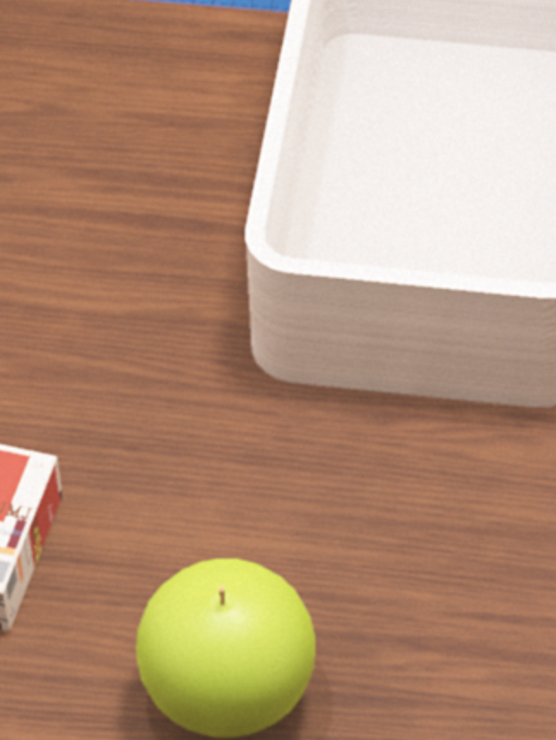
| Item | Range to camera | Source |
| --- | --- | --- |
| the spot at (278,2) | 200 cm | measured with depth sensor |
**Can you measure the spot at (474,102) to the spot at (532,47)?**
3.3 cm.

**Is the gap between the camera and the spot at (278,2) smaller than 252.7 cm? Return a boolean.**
True

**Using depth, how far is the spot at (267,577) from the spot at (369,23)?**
26.1 cm.

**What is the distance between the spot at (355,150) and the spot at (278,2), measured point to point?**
100.2 cm.

